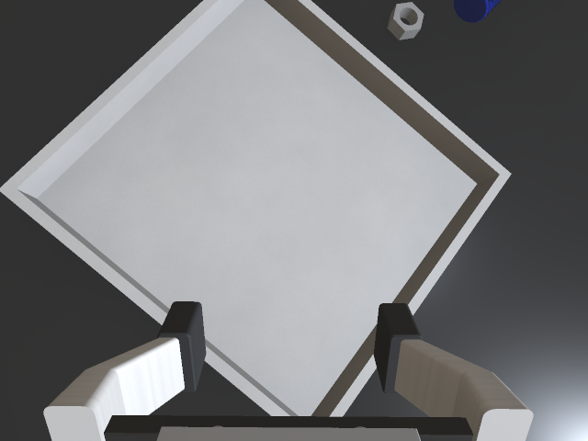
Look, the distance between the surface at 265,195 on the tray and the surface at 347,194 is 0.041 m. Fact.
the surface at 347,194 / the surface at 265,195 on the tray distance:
0.041 m.
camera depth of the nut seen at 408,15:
0.225 m.
